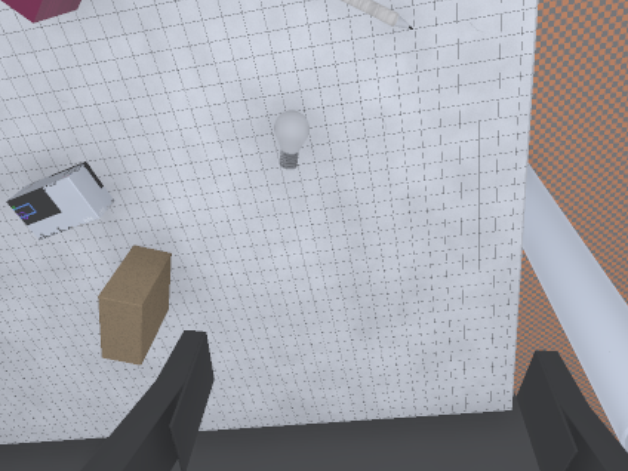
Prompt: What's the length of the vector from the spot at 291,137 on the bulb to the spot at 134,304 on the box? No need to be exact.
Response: 7 inches

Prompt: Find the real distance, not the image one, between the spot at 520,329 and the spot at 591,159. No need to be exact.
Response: 20 inches

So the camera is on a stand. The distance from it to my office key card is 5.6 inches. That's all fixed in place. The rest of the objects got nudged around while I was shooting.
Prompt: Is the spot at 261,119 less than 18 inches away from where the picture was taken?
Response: yes

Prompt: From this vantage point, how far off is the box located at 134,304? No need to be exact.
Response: 15 inches

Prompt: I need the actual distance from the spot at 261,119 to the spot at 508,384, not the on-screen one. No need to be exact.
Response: 15 inches

